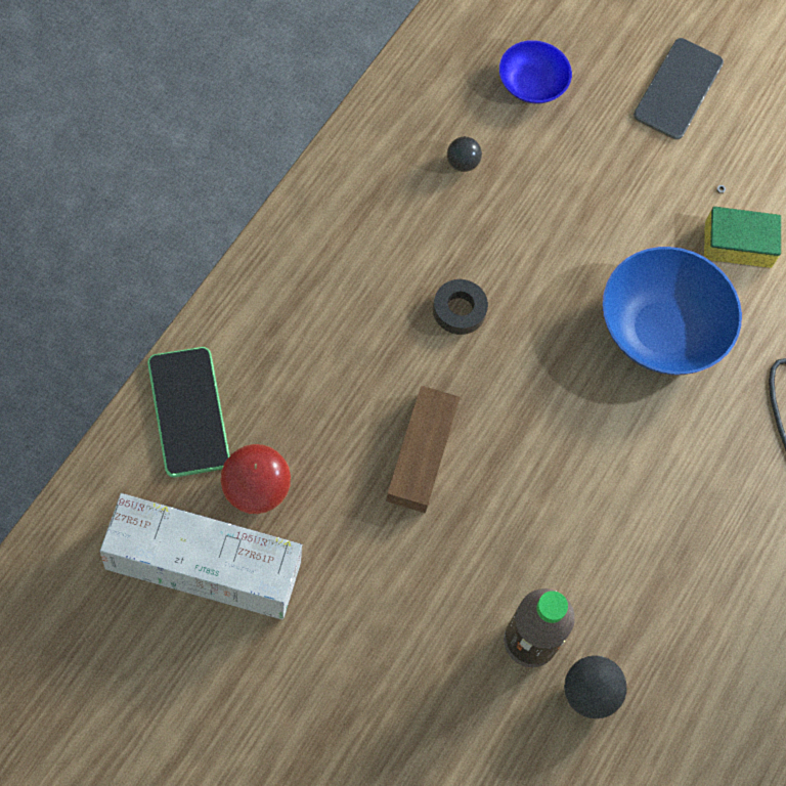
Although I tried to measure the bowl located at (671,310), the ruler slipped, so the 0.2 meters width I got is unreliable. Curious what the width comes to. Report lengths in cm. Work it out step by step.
Distance from the camera ~ 187.8 cm
Edges: (604, 311), (741, 311)
Apparent size = 741 - 604 = 137 px
Focal length ~ 1600 px
True size = distance from the camera * apparent size / focal length = 187.8 * 137 / 1600 = 16.1 cm
